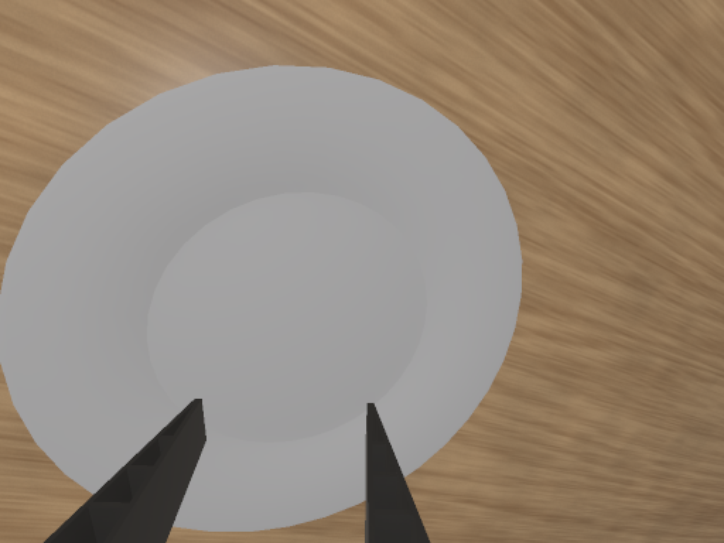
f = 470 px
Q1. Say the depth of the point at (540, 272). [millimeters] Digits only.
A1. 284

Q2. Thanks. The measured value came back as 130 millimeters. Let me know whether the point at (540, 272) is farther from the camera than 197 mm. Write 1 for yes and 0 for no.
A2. 0

